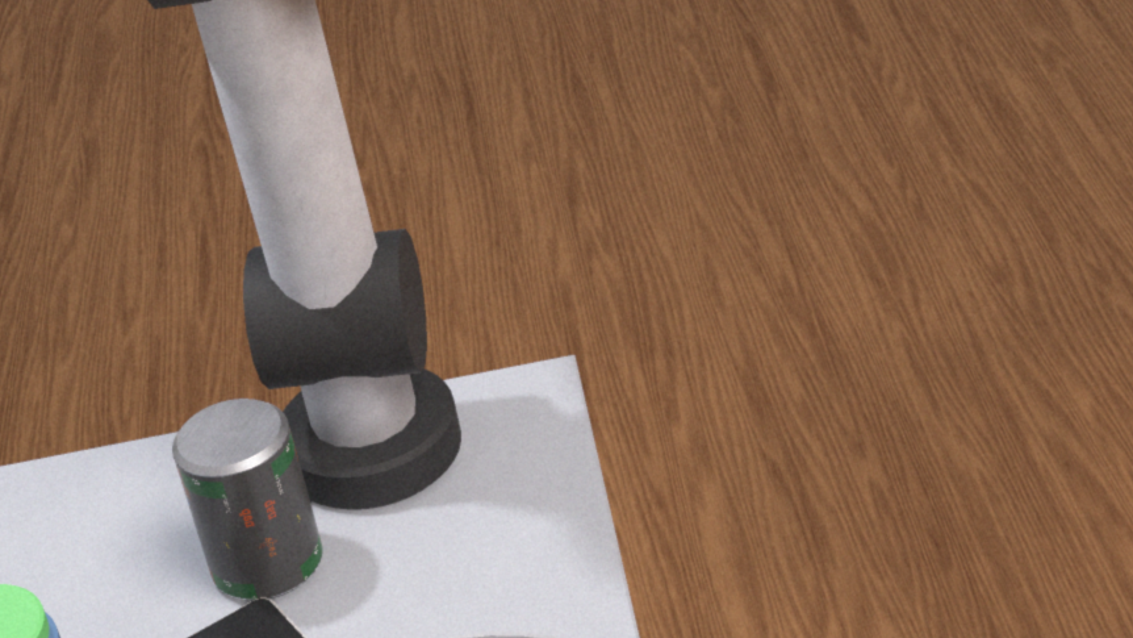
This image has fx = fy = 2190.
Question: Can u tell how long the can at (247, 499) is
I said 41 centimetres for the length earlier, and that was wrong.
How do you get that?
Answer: Depth ≈ 137.3 cm
Endpoints: (219, 402), (279, 595)
Span in pixels = √((279 - 219)² + (595 - 402)²) = 202 px
Actual span = depth × span in pixels / focal length = 137.3 × 202 / 2190 = 12.7 cm
